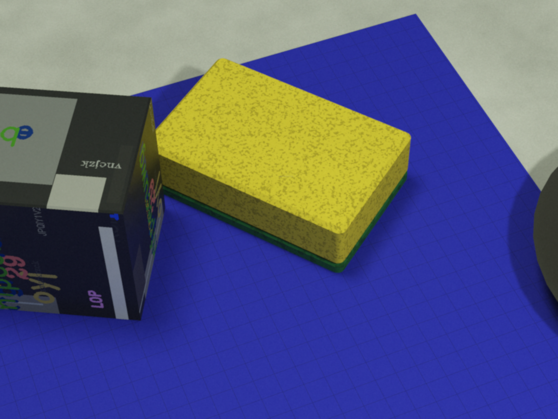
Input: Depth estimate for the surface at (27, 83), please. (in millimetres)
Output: 645 mm
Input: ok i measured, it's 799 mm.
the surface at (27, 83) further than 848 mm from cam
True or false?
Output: False
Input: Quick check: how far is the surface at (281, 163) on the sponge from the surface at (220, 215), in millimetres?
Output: 48 mm
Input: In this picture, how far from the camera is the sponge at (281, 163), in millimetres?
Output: 698 mm
